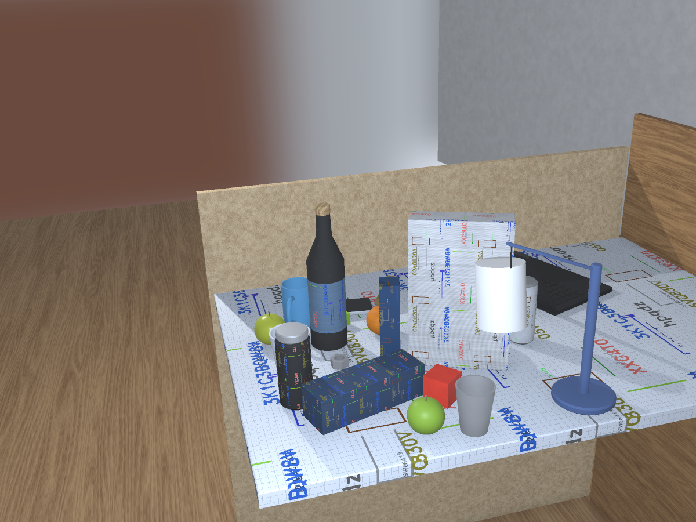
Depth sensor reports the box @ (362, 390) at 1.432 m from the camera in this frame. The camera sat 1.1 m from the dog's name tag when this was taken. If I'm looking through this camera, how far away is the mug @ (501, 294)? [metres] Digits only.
1.357

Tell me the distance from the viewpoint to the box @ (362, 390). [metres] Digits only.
1.432

